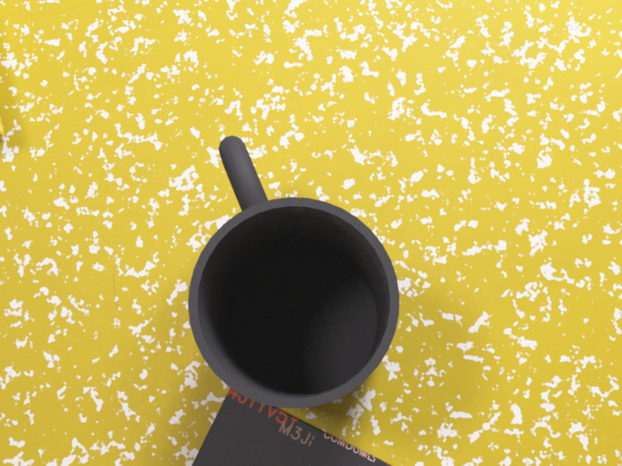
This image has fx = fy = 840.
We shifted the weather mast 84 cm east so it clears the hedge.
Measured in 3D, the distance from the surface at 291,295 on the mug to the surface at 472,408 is 8.9 cm.
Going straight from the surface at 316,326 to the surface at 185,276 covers 6.1 cm.
